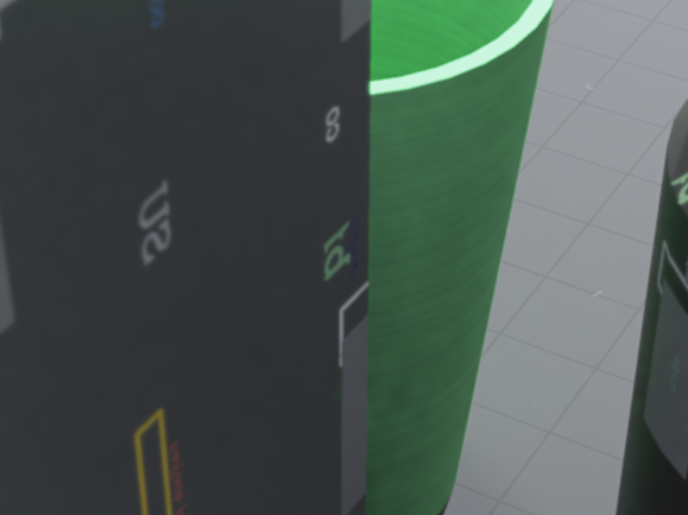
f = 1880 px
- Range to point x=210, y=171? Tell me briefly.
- Close to 22.6 centimeters.
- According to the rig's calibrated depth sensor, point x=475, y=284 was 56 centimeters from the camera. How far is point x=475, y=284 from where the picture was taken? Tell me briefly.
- I'll go with the given 56 centimeters.
